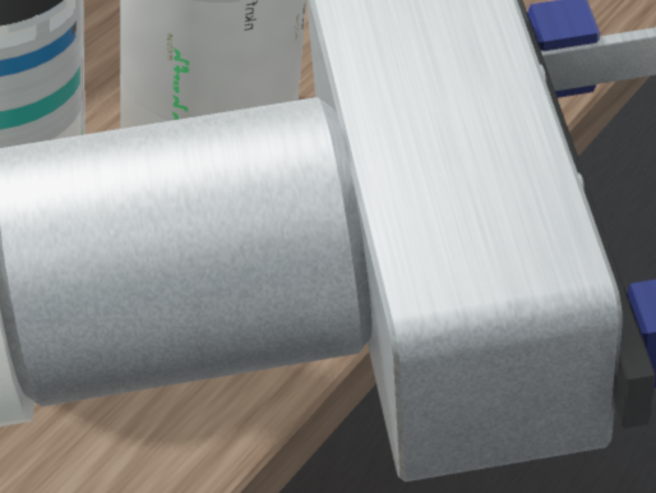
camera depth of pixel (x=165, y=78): 76 cm
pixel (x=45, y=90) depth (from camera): 65.2 cm
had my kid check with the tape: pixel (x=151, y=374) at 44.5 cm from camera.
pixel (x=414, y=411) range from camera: 42.1 cm
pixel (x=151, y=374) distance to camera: 44.5 cm
